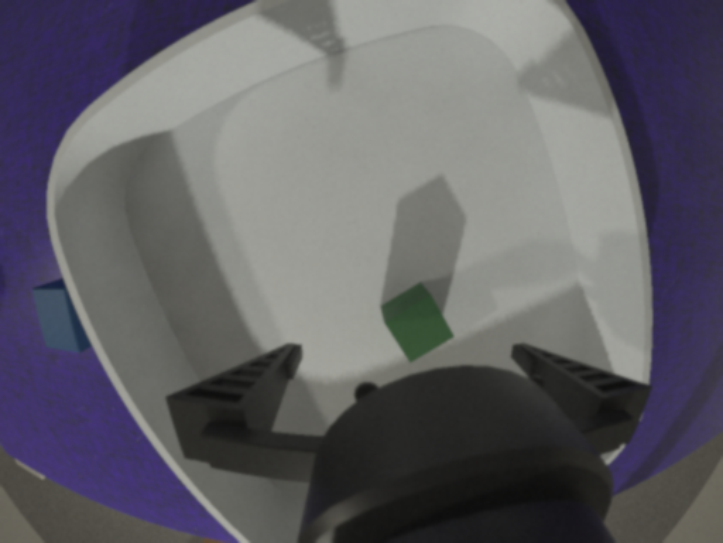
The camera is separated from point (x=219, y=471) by 0.157 metres.
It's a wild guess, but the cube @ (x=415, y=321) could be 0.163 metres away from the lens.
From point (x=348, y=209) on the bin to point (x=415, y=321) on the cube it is 0.065 metres.
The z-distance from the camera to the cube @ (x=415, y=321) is 0.149 metres.
